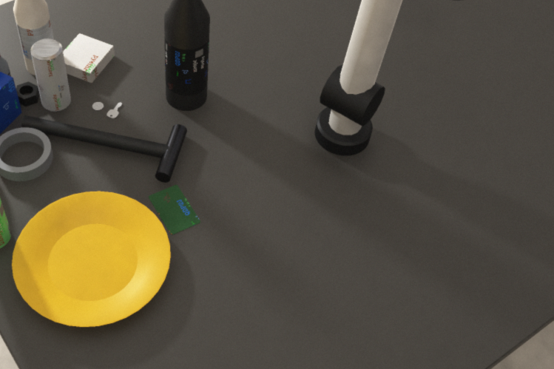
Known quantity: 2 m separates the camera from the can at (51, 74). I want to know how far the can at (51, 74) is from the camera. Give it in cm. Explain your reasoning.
Distance from the camera = 200.0 cm (from the question)
There's nothing to calculate: the depth is 200.0 cm.
